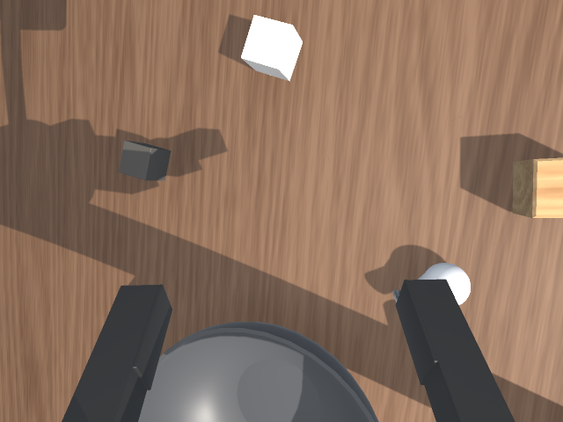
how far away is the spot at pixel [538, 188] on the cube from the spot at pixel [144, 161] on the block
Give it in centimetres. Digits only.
28.8
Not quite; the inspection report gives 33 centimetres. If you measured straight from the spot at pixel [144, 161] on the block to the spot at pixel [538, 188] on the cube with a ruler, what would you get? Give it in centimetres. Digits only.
33
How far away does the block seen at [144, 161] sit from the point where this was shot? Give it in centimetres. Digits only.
33.2
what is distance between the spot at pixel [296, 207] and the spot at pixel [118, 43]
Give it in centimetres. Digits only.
26.7
